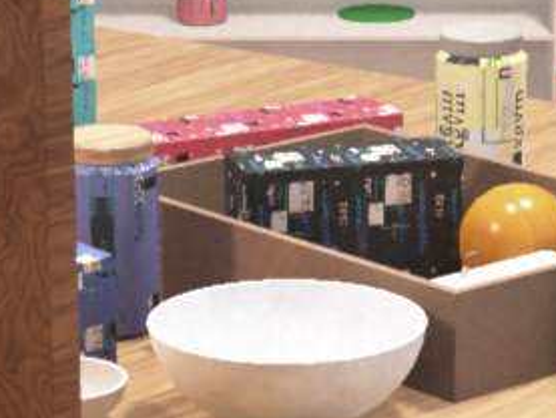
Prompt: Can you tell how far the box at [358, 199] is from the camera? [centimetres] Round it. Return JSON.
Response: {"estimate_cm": 229}

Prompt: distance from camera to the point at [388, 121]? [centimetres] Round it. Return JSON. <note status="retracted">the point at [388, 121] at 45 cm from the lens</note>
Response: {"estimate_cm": 254}

